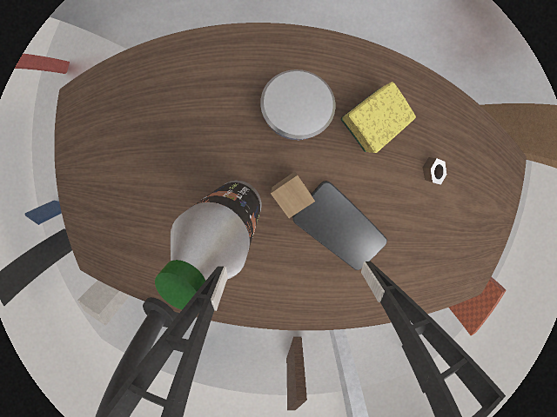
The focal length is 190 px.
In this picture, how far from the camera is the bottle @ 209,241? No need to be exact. 11 cm
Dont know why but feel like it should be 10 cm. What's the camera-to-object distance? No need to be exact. 11 cm
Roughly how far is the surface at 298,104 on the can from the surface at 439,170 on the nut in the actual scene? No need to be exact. 25 cm
